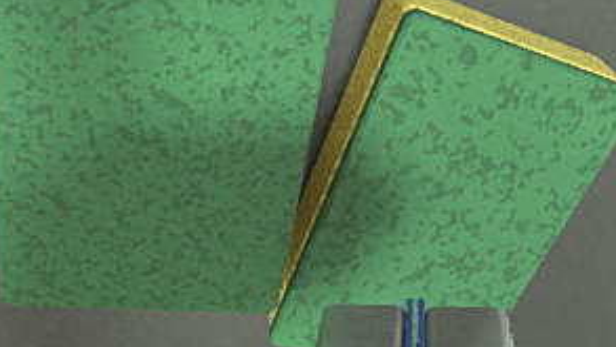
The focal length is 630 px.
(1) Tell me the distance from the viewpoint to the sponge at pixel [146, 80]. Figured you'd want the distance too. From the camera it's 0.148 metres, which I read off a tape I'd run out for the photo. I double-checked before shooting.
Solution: 0.148 metres.
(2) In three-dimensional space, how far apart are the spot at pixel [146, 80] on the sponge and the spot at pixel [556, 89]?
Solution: 0.104 metres.
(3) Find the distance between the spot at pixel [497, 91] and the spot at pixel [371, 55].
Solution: 0.036 metres.
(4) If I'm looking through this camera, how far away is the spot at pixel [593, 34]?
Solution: 0.188 metres.
